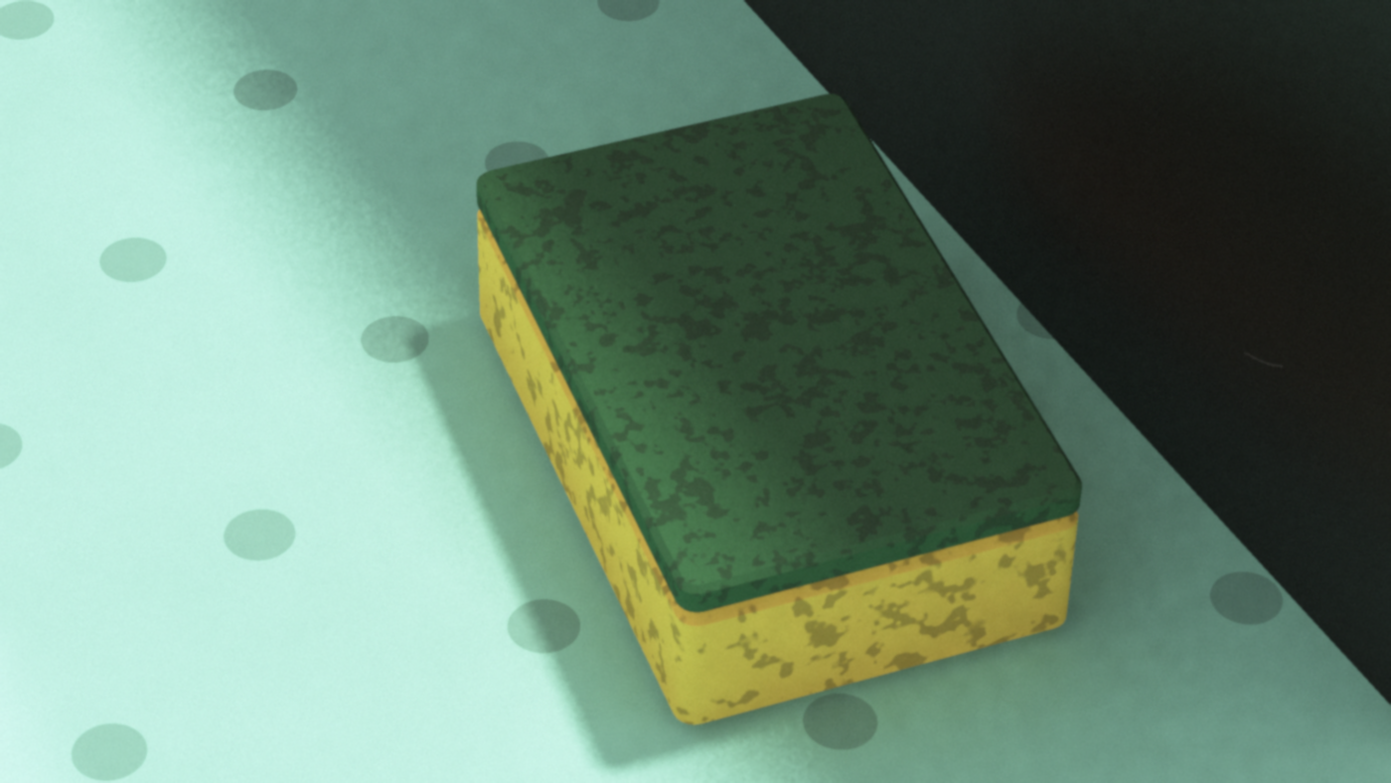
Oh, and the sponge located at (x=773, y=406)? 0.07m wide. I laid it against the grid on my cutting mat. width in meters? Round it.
0.07m
